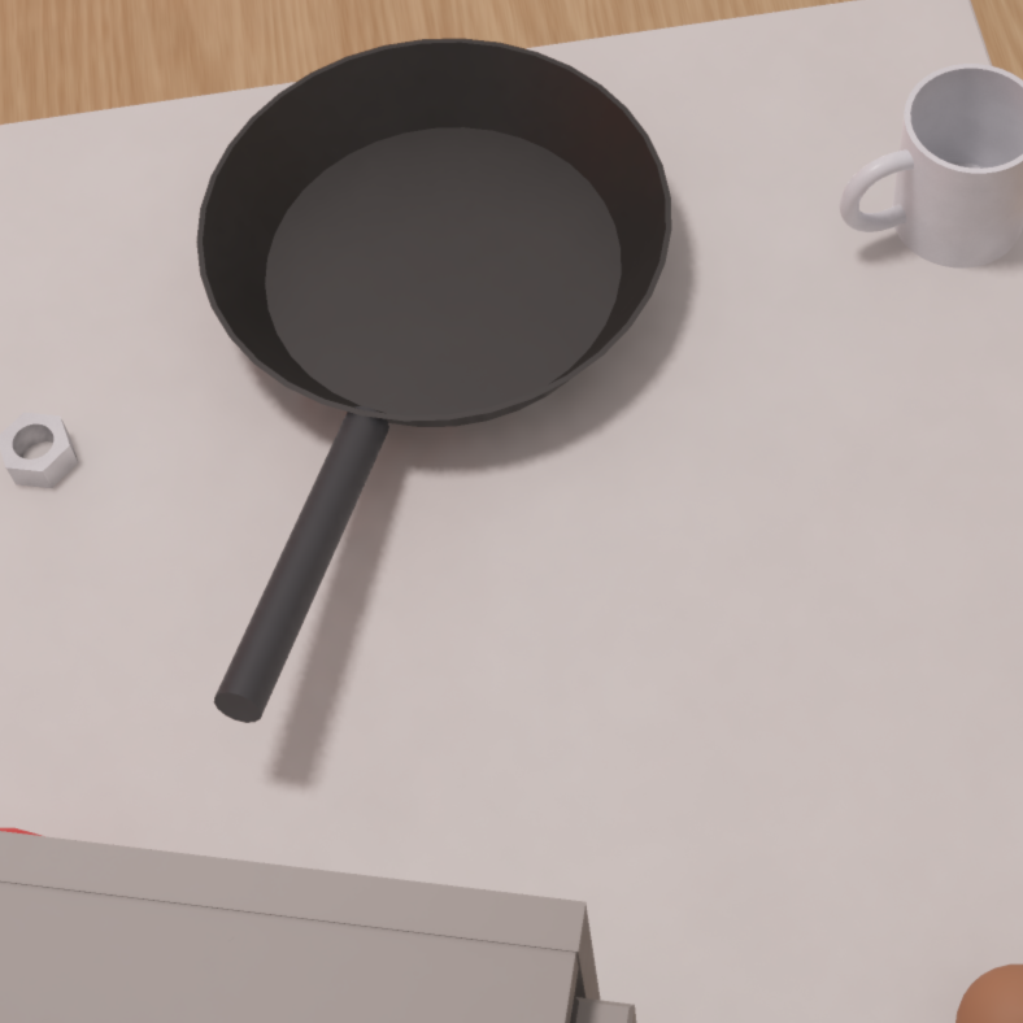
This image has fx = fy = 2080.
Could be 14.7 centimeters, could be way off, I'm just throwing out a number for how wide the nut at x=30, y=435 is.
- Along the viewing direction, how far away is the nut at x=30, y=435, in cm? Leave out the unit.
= 103.2
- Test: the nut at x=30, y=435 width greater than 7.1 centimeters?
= no
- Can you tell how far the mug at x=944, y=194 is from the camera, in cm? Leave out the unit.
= 103.6
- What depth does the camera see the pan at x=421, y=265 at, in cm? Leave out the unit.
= 108.6
